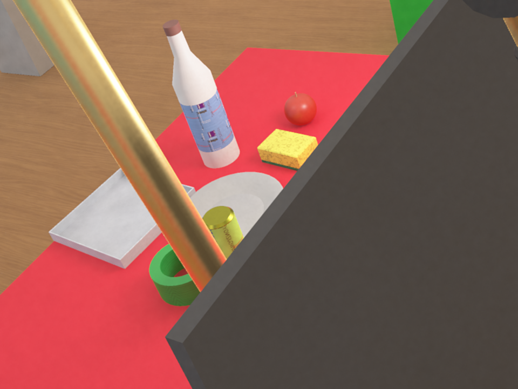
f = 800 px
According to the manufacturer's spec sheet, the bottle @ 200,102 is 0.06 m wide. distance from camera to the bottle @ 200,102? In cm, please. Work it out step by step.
Actual size ≈ 6.0 cm (as stated)
Edges: (178, 100), (215, 86)
Apparent size = √((215 - 178)² + (100 - 86)²) = 40 px
Distance = focal length · actual size / apparent size = 800 · 6.0 / 40 = 120.0 cm
